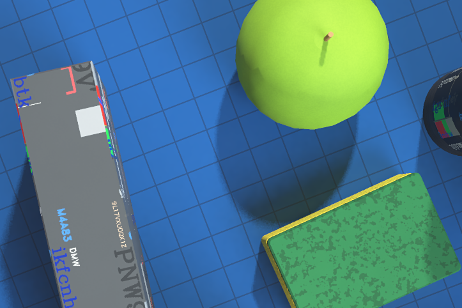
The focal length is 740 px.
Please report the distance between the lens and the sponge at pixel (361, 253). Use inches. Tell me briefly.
Estimated at 16 inches.
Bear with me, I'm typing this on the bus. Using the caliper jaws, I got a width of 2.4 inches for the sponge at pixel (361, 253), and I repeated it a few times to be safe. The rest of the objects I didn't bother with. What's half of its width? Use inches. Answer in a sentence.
That comes to 1.2 inches.
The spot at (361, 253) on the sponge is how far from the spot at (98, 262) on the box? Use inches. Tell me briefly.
Straight line: 5.9 inches.
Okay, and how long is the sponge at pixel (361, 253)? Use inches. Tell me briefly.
3.7 inches end to end.
